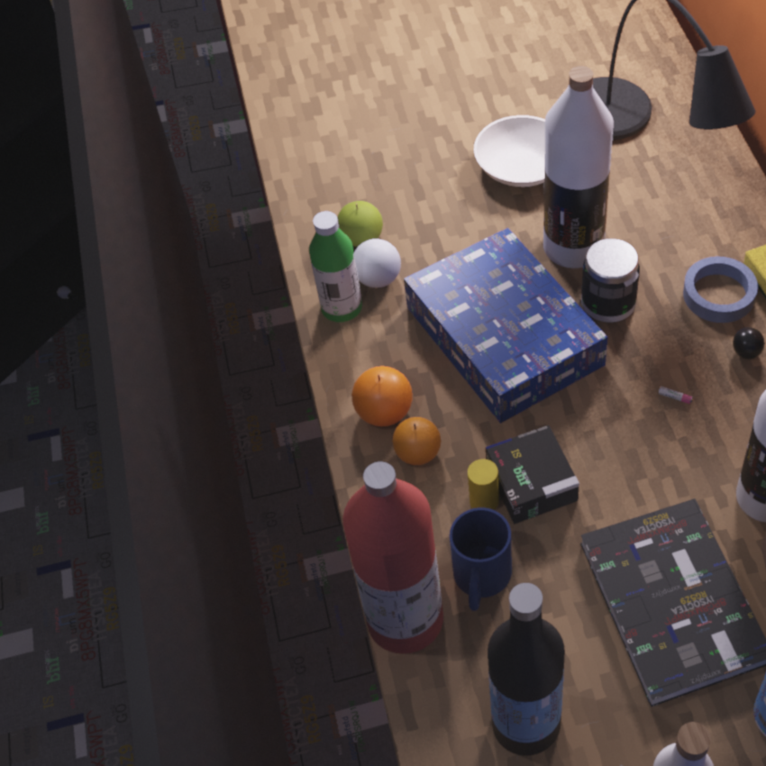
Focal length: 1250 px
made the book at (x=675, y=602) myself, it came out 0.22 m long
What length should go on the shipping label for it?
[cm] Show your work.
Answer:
Actual size ≈ 22.0 cm (as stated)
There's nothing to calculate: the length is 22.0 cm.
